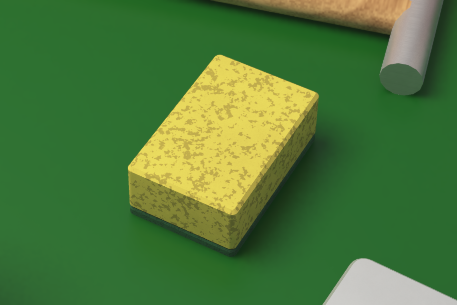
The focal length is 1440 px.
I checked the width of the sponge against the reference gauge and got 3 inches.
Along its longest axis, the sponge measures 4 inches.
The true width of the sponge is 3 inches.
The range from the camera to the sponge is 31 inches.
